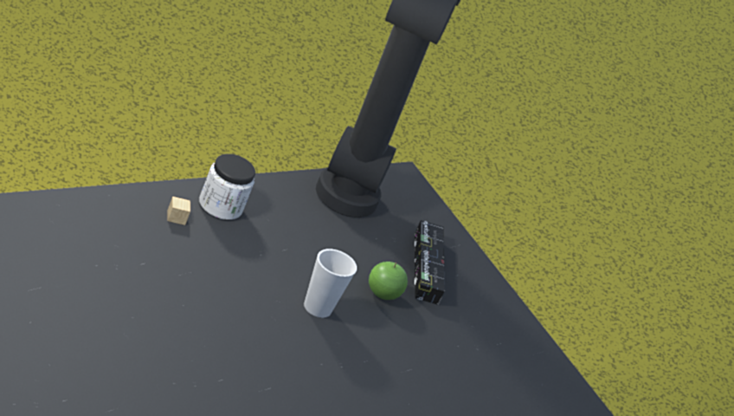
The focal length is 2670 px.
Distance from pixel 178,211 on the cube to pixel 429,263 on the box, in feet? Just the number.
1.6
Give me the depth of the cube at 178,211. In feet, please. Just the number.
15.9
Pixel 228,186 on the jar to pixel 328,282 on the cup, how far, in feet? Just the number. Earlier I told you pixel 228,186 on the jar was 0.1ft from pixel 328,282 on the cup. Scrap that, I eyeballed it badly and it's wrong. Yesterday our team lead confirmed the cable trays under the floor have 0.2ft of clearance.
0.9
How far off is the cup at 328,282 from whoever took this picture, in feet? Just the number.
15.5
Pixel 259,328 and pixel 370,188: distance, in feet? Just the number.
1.5
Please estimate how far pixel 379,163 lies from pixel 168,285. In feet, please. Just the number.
1.7
